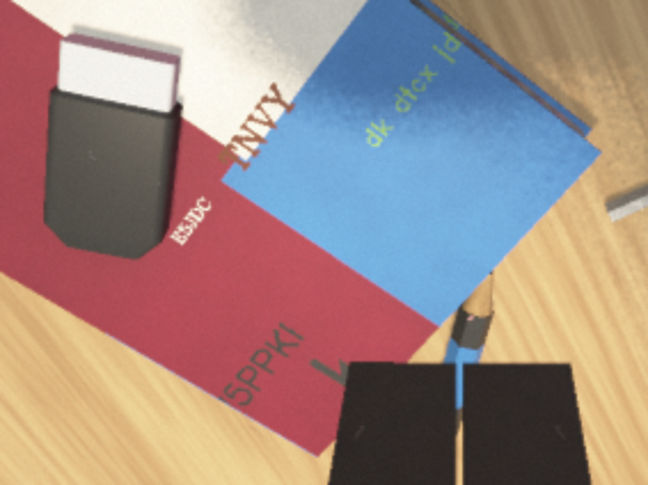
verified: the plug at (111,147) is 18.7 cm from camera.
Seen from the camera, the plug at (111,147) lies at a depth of 18.7 cm.
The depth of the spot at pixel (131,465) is 25.4 cm.
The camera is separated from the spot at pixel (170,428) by 24.7 cm.
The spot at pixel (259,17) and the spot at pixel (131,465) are 12.8 cm apart.
